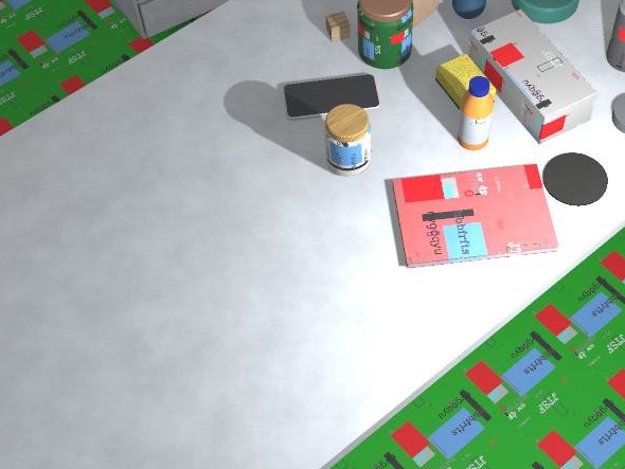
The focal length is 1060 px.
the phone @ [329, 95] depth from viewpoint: 1.7m
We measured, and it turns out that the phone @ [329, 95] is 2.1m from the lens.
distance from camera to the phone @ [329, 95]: 2.1m
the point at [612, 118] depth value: 2.04m
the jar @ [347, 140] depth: 1.91m
